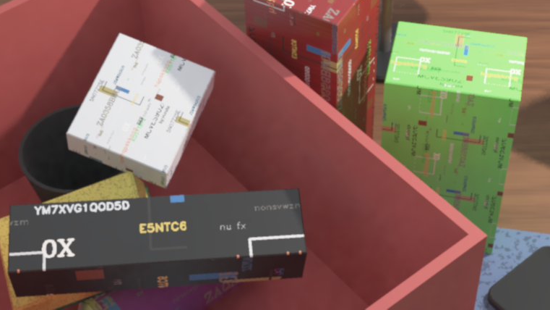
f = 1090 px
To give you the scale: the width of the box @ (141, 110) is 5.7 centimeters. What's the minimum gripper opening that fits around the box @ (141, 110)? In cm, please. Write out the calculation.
Actual size: about 5.7 cm (from the question)
There's nothing to calculate: the width is 5.7 cm.
